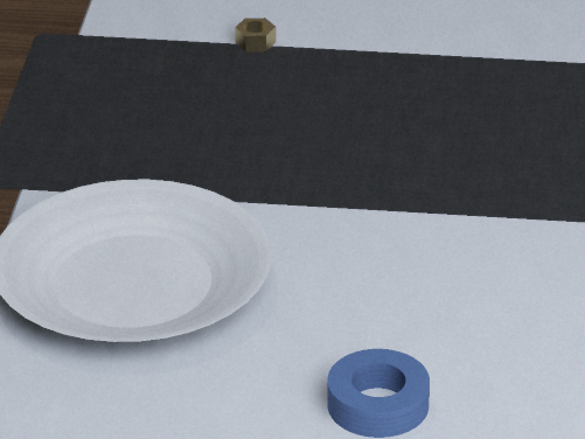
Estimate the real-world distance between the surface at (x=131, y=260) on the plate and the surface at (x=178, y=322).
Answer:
8 centimeters
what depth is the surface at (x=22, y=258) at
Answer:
157 centimeters
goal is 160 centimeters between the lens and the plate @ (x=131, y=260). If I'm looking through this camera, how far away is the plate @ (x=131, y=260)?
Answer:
159 centimeters
